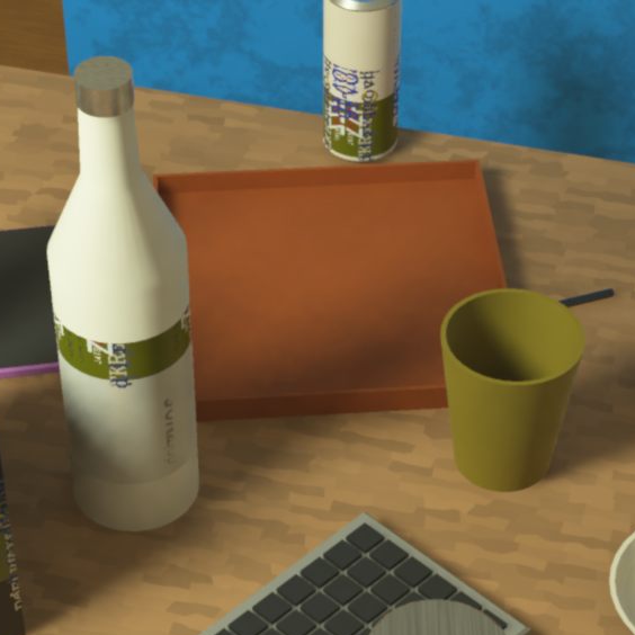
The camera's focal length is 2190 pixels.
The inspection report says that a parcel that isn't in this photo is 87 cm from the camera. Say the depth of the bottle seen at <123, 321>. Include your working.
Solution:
Actual size ≈ 7.4 cm
Opposite edges: (53, 298), (189, 288)
Size in the image = √((189 − 53)² + (298 − 288)²) = 136 px
Distance = focal length × actual size ÷ size in the image = 2190 × 7.4 ÷ 136 = 119.2 cm
